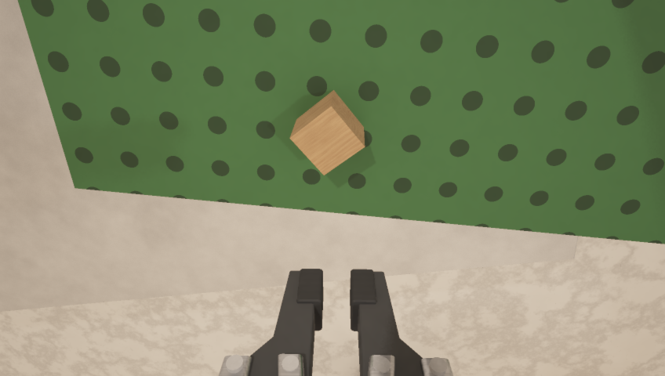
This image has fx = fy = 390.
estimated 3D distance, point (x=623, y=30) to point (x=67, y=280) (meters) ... 0.63
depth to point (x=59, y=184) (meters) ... 0.4
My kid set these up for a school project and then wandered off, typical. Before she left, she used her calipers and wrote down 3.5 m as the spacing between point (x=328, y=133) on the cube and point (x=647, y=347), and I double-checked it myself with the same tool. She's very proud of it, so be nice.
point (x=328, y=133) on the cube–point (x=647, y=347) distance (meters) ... 3.5
